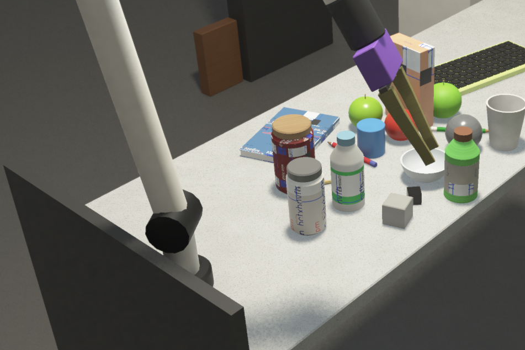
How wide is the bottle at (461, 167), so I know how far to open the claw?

6cm

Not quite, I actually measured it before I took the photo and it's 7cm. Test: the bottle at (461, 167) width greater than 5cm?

yes

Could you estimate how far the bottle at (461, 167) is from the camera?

169cm

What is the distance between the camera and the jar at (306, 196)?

160cm

